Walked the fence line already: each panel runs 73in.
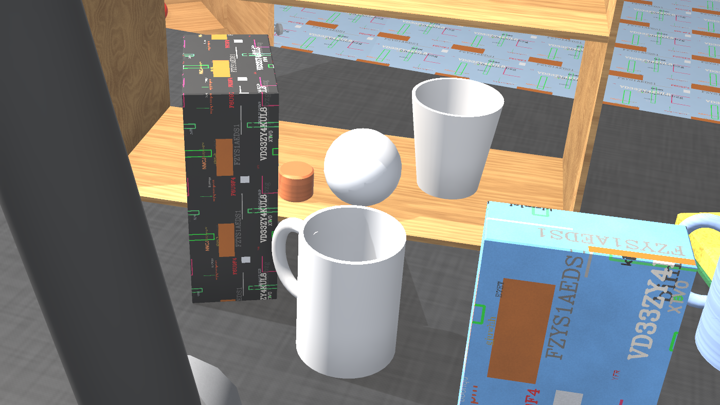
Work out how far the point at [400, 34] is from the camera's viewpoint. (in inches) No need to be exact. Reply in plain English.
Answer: The range from the camera to the point at [400, 34] is 142in.
